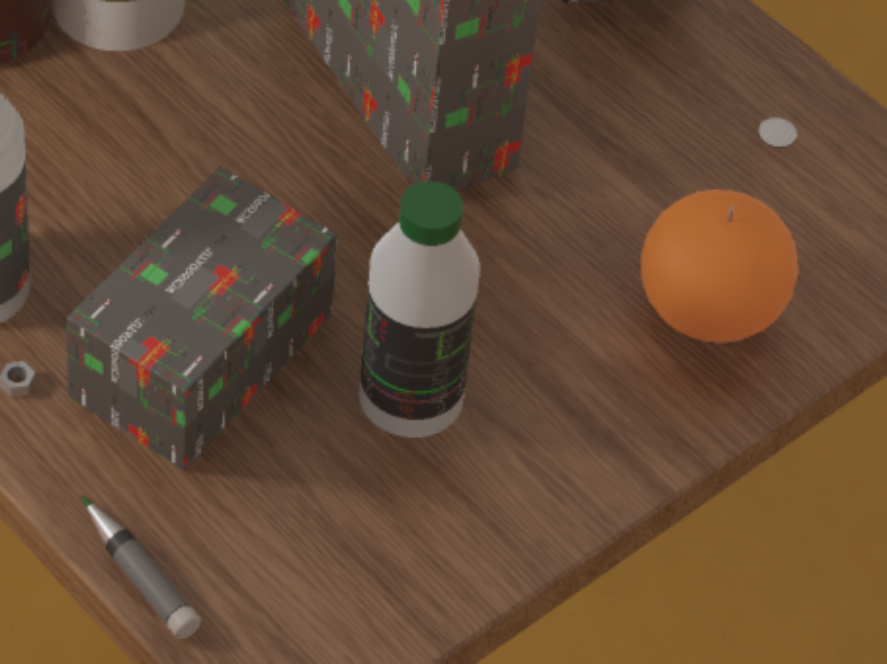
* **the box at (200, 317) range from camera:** 1.62 meters
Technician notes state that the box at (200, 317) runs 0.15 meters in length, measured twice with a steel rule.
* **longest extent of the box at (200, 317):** 0.15 meters
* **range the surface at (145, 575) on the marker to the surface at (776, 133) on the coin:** 0.48 meters
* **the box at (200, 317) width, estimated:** 0.1 meters
